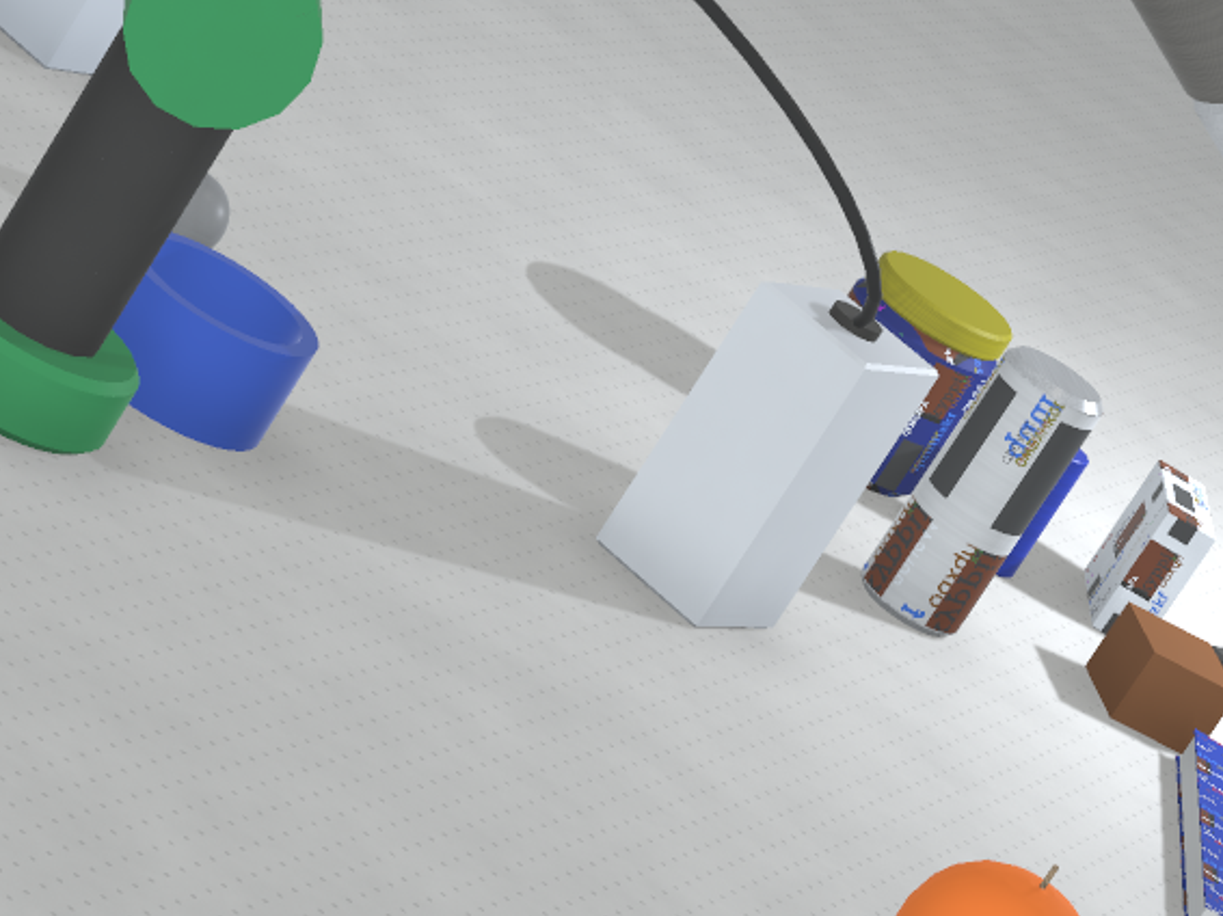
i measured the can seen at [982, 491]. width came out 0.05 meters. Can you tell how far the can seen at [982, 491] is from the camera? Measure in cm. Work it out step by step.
Real size = 5.0 cm (from the question)
Opposite edges: (933, 460), (1027, 522)
Size in pixels = √((1027 - 933)² + (522 - 460)²) = 113 px
Focal length ≈ 5950 px
Depth = focal length · real size / size in pixels = 5950 · 5.0 / 113 = 263.3 cm
